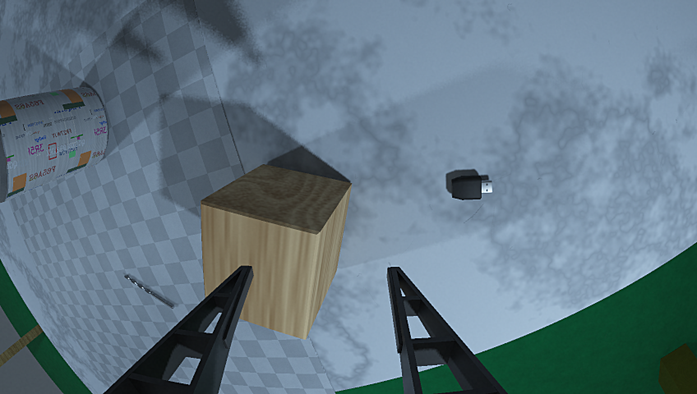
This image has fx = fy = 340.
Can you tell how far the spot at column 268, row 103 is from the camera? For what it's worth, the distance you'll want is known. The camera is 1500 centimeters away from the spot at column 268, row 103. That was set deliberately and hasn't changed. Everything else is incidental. 1500 centimeters can't be right. It looks like about 20.9 centimeters.
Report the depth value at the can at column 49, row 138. 17.8 centimeters
